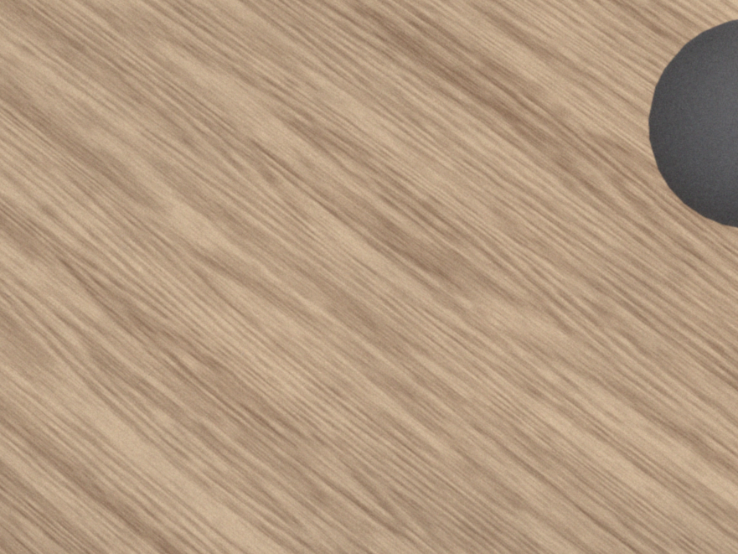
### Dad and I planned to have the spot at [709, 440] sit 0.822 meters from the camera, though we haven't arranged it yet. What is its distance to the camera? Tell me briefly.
Roughly 0.612 meters from the viewpoint.

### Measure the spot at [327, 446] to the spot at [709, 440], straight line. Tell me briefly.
About 0.127 meters, straight-line.

